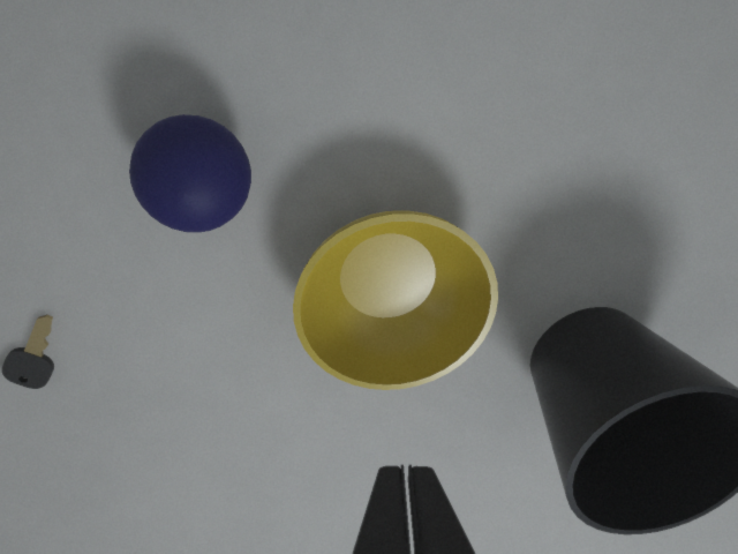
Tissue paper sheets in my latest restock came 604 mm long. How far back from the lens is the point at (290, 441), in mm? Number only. 300
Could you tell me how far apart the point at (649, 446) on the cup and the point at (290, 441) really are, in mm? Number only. 186
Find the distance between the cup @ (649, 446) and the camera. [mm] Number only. 270
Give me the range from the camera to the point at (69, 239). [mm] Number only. 230
